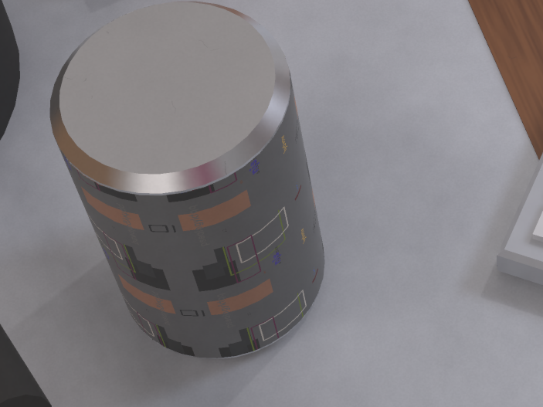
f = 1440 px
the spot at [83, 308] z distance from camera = 0.523 m
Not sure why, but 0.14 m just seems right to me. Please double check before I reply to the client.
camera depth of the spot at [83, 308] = 0.523 m
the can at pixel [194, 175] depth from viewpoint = 0.414 m
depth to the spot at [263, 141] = 0.42 m
